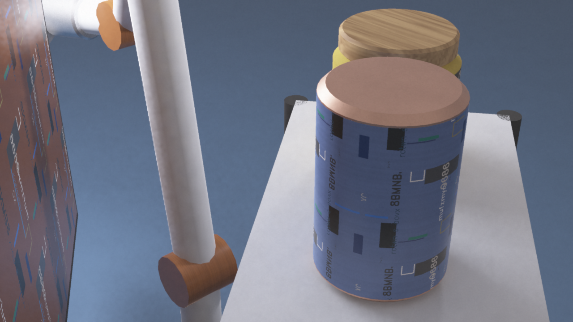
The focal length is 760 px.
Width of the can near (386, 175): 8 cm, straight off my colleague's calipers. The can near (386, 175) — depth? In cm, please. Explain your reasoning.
Real size = 8.0 cm (your figure)
Edge pixels: (314, 169), (457, 188)
Size in the image = sqrt((457 - 314)^2 + (188 - 169)^2) = 144 px
Distance = focal length * real size / size in the image = 760 * 8.0 / 144 = 42.2 cm
